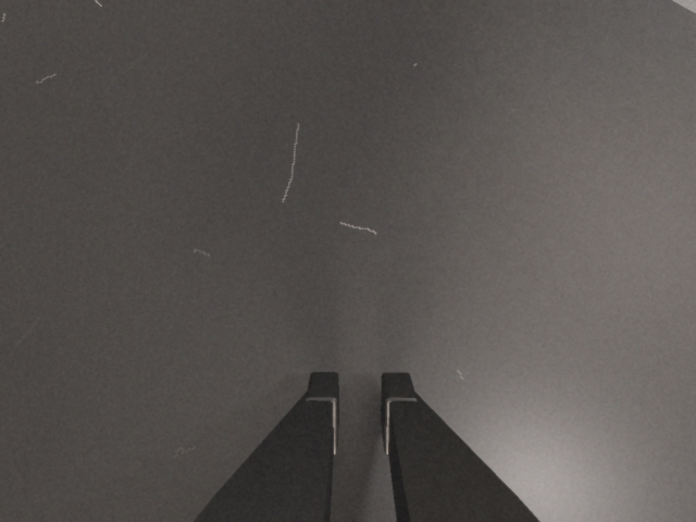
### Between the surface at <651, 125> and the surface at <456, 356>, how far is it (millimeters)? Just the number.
134

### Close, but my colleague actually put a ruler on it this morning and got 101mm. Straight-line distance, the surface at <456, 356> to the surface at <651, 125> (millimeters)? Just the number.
101

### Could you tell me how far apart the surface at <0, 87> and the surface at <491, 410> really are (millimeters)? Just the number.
164

